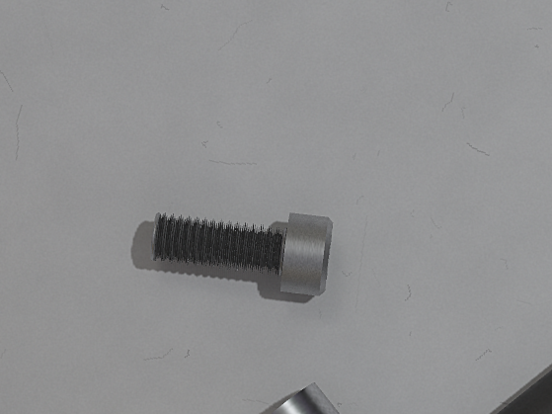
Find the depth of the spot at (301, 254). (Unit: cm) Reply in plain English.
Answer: Approximately 73.6 cm.
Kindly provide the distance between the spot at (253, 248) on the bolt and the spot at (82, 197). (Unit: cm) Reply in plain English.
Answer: The distance is about 6.1 cm.
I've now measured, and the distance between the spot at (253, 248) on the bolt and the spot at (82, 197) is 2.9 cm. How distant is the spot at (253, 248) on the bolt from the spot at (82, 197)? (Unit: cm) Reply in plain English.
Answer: Straight line: 2.9 cm.
